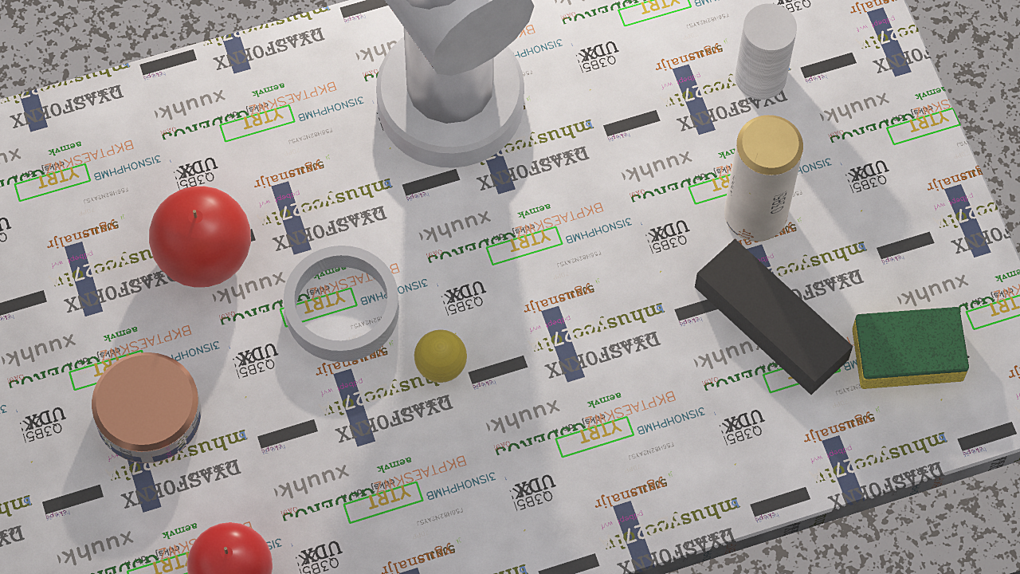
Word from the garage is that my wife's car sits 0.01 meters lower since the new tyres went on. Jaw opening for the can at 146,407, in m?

0.08 meters

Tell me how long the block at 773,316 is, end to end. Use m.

0.14 meters

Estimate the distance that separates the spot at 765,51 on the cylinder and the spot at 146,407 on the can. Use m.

0.58 meters

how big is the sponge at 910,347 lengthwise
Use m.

0.09 meters

